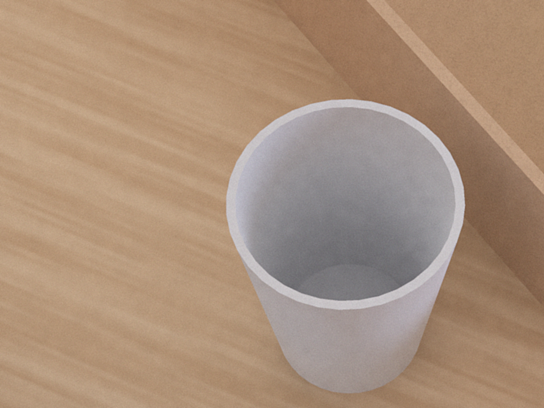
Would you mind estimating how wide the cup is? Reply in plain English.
7.5 cm or so.

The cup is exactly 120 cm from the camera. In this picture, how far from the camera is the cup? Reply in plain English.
The depth is 120 cm.

